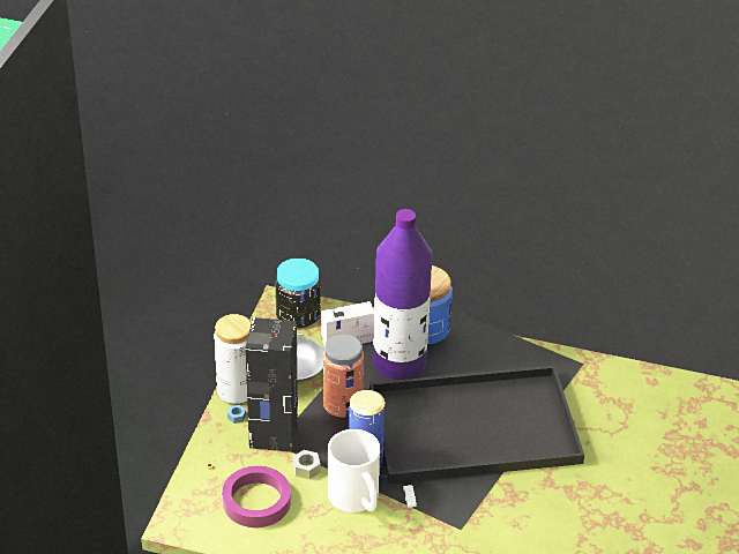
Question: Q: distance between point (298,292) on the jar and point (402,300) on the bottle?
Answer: My estimate is 0.23 meters.

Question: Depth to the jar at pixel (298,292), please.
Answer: It's about 2.88 meters away.

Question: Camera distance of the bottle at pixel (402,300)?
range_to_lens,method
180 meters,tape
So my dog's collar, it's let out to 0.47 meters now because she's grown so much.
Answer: I think there's been a mix-up: it looks like 2.74 meters, not 180 meters.

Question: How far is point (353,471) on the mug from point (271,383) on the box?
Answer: ~0.19 meters

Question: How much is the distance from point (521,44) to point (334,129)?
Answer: Around 0.7 meters.

